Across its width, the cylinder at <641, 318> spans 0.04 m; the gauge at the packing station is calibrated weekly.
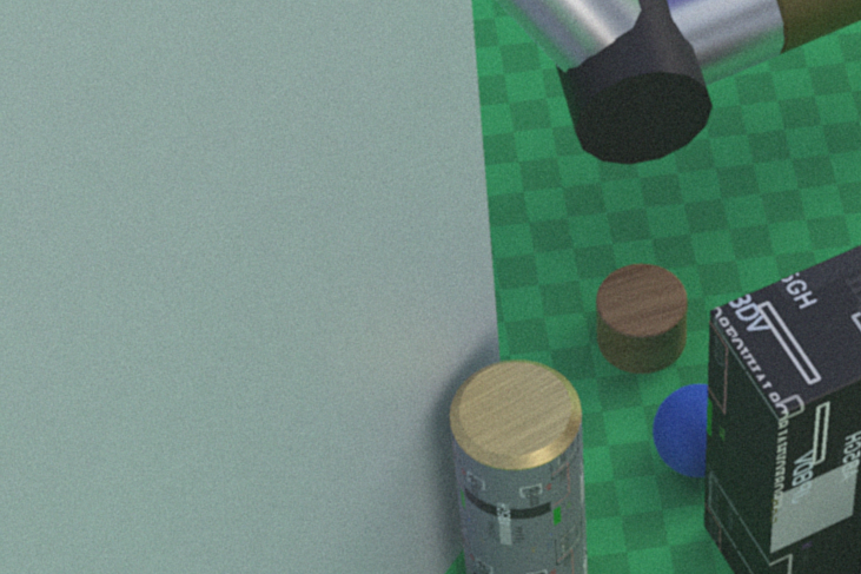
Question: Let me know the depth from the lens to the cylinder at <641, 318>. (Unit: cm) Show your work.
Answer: Real size = 4.0 cm (as stated)
Edge pixels: (596, 318), (686, 318)
Apparent size = 686 − 596 = 90 px
Focal length ≈ 2800 px
Distance from the camera = focal length × real size / apparent size = 2800 × 4.0 / 90 = 124.4 cm
